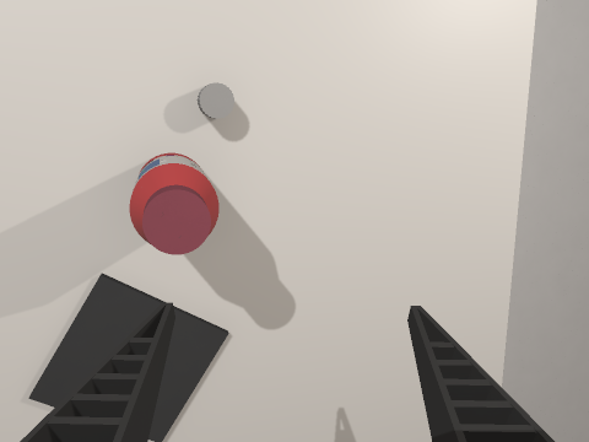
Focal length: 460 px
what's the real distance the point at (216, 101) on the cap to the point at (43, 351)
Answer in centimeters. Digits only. 19.7
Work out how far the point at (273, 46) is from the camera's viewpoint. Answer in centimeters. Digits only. 28.9
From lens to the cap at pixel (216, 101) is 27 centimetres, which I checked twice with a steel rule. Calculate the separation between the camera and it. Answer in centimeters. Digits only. 27
